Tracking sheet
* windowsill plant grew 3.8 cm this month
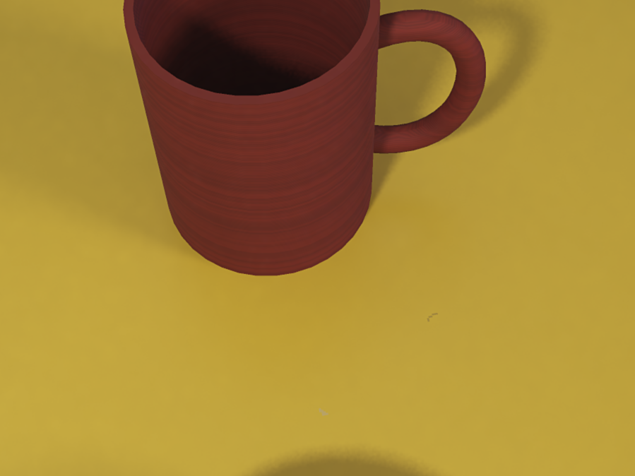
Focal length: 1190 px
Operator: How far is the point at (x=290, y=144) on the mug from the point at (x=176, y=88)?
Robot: 3.9 cm
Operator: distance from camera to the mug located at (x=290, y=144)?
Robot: 35.6 cm
